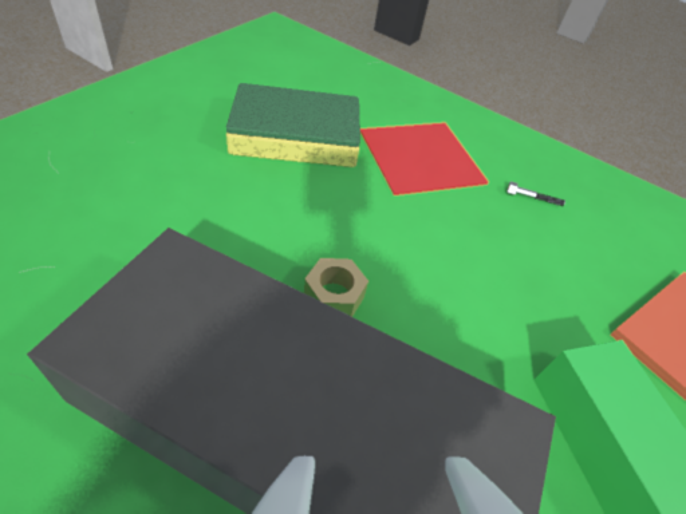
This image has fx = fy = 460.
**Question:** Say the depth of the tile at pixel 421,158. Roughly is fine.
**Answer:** Approx. 38 cm.

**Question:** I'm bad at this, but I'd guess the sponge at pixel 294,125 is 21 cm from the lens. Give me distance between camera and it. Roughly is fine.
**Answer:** Approx. 35 cm.

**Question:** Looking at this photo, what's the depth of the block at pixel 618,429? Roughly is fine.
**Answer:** Approx. 21 cm.

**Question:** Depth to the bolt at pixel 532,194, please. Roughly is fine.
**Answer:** Approx. 36 cm.

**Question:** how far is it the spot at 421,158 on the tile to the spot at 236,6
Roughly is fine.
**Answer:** Approx. 249 cm.

